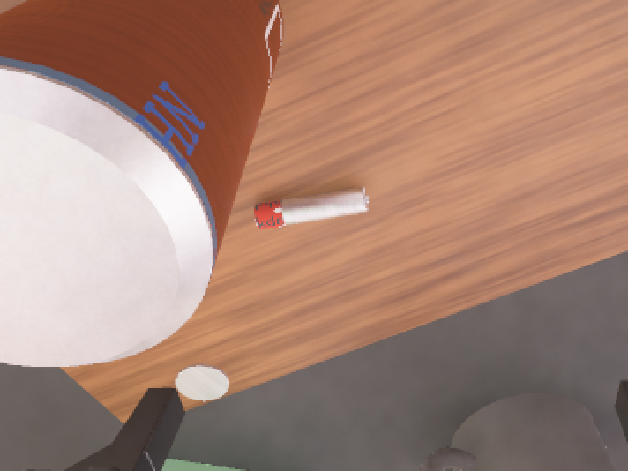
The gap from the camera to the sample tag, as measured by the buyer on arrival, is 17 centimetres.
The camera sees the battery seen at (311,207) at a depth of 23 centimetres.
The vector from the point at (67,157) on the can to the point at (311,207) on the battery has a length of 15 centimetres.
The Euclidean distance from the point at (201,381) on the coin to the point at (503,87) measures 20 centimetres.
